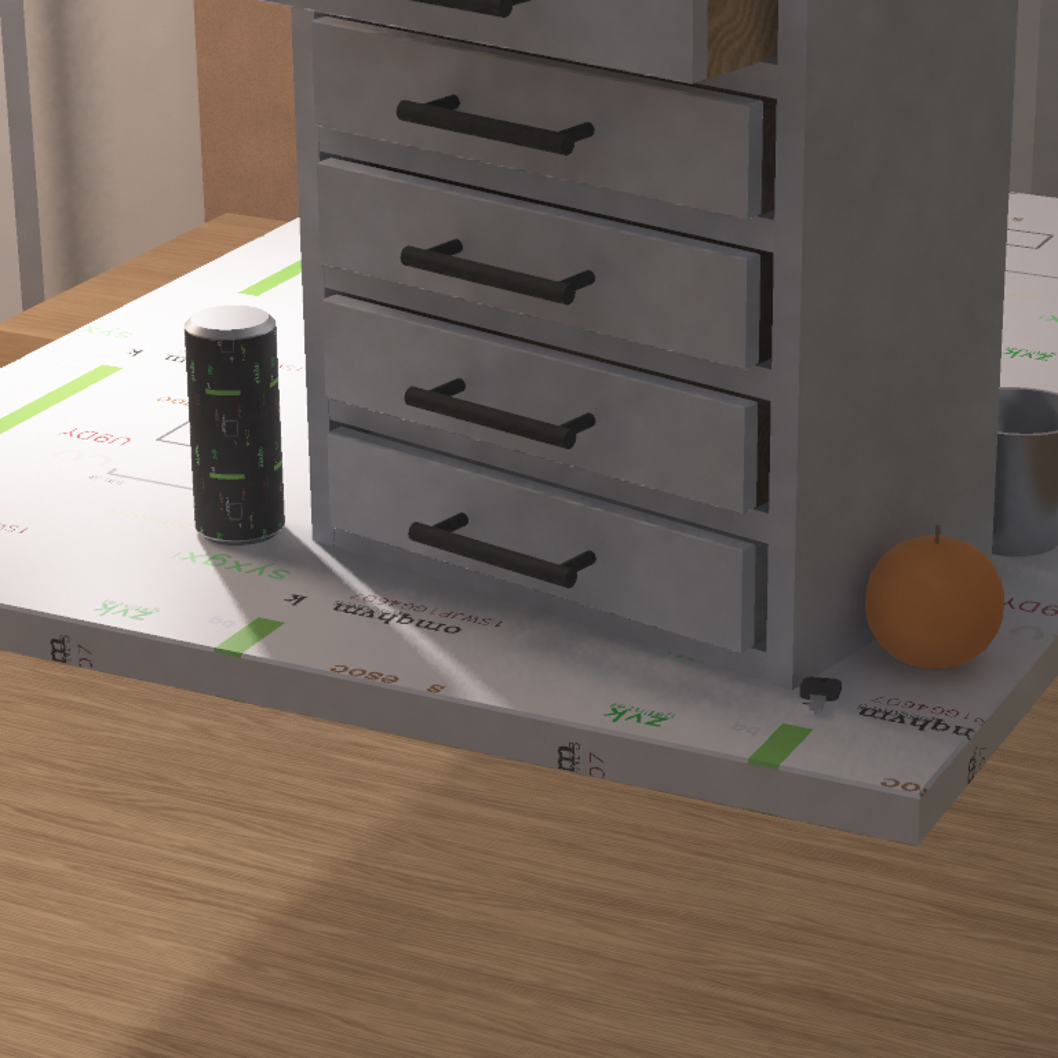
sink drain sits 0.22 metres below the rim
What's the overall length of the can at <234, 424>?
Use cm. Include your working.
Distance from the camera ≈ 186.0 cm
Opposite edges: (229, 305), (240, 544)
Apparent size = √((240 − 229)² + (544 − 305)²) = 239 px
Focal length ≈ 3180 px
Actual size = distance from the camera × apparent size / focal length = 186.0 × 239 / 3180 = 14.0 cm
